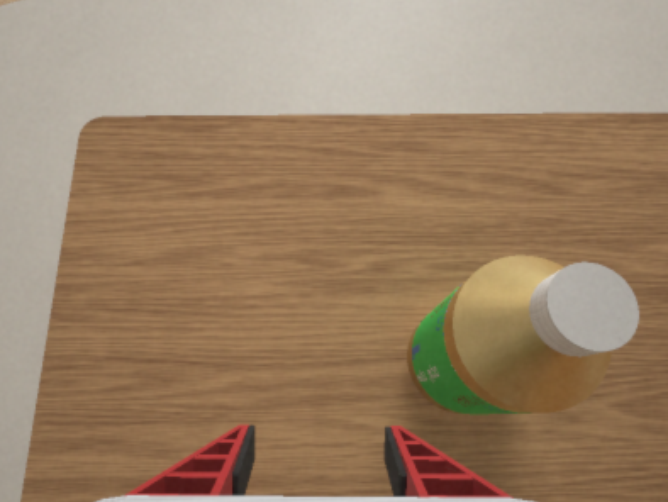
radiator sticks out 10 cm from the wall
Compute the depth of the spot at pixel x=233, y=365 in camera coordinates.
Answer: Approx. 28 cm
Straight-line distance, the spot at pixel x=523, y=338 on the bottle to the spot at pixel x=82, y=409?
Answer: Approx. 25 cm
